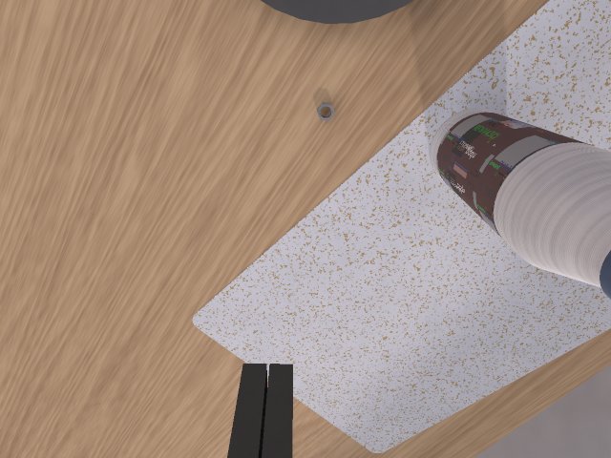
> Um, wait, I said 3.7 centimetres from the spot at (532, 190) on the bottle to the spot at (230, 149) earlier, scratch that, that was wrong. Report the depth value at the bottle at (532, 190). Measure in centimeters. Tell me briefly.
Somewhere near 12.8 centimetres.
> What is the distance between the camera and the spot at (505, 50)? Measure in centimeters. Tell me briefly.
The depth is 20.4 centimetres.
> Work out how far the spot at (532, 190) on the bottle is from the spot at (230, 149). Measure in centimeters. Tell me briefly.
It's about 16.9 centimetres.
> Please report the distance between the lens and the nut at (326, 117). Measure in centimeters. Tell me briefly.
21.8 centimetres from the camera.
